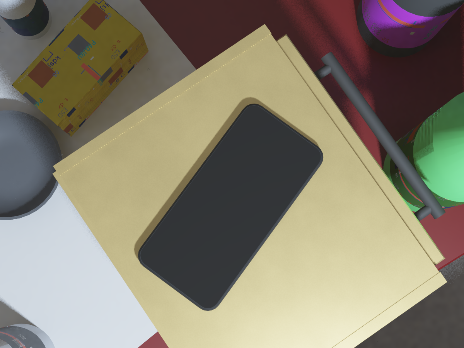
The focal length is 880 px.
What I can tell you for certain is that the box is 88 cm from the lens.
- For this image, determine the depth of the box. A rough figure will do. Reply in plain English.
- 88 cm from the camera.
